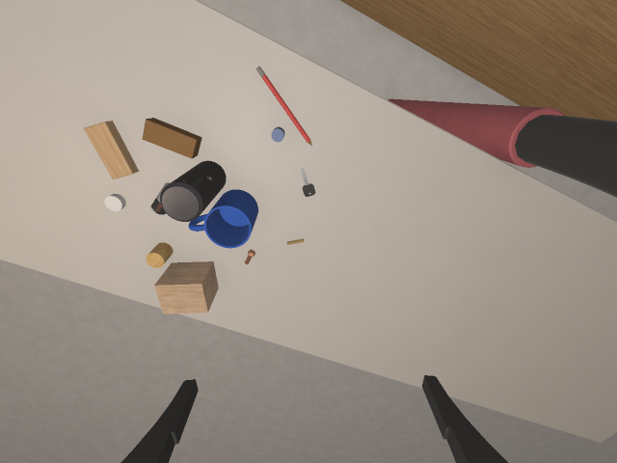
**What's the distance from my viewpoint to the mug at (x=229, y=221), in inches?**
Roughly 20.1 inches.

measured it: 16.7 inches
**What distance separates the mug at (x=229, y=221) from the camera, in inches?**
16.7 inches.

